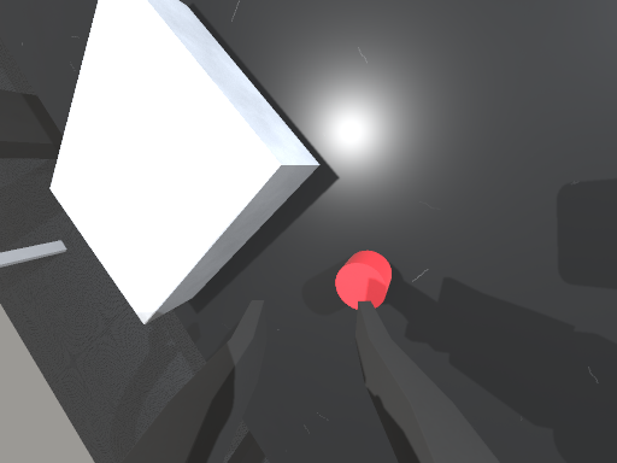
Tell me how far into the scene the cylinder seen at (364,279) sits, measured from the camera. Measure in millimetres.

159 millimetres

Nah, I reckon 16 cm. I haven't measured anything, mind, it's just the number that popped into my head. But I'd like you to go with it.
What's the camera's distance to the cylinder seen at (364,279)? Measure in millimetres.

159 millimetres

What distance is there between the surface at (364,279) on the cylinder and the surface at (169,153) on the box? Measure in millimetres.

151 millimetres

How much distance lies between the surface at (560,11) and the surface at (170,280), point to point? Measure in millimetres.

276 millimetres

